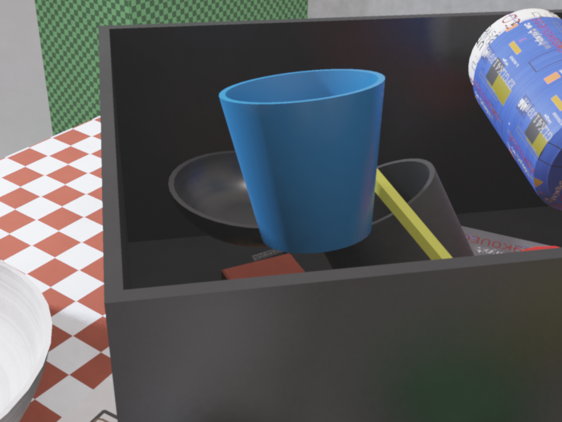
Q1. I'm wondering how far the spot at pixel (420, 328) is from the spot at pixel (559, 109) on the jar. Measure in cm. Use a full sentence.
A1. The Euclidean distance from the spot at pixel (559, 109) on the jar to the spot at pixel (420, 328) measures 21 centimetres.

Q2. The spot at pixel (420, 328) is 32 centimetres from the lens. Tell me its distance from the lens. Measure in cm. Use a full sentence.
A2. The distance between the lens and the spot at pixel (420, 328) is 32 centimetres.

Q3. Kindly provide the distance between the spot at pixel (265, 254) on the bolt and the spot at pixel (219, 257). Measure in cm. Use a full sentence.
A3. The Euclidean distance from the spot at pixel (265, 254) on the bolt to the spot at pixel (219, 257) measures 3 centimetres.

